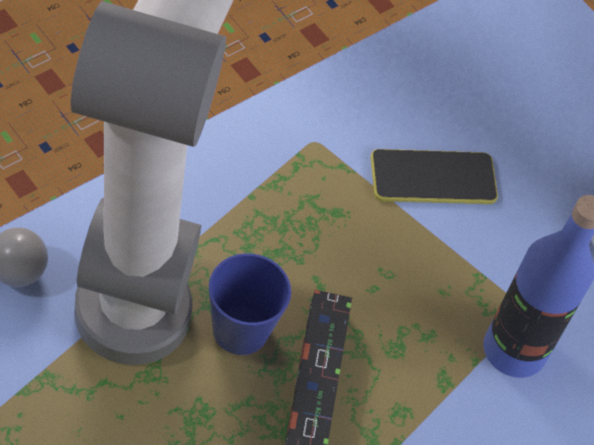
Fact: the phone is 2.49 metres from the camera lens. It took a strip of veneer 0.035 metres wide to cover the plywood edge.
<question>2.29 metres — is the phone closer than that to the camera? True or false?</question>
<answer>False</answer>
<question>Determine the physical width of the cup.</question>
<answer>Approximately 0.11 metres</answer>
